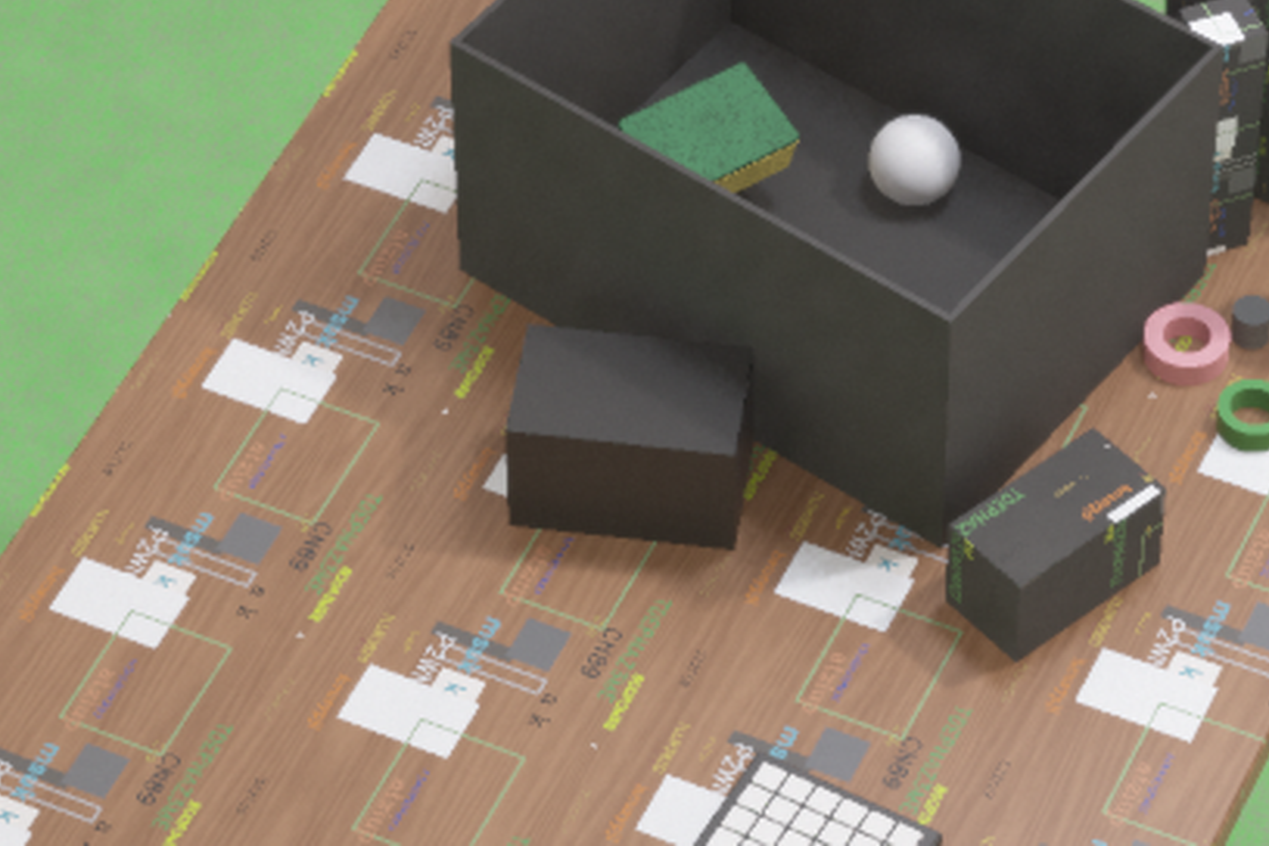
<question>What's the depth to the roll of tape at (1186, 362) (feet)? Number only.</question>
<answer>13.3</answer>
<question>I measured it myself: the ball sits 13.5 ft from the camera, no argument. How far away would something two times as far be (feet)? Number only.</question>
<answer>27</answer>
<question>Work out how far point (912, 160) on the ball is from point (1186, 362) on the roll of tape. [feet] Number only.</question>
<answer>0.8</answer>
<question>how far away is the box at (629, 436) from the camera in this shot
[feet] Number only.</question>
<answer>12.8</answer>
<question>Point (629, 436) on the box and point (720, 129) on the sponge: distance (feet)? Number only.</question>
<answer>0.9</answer>
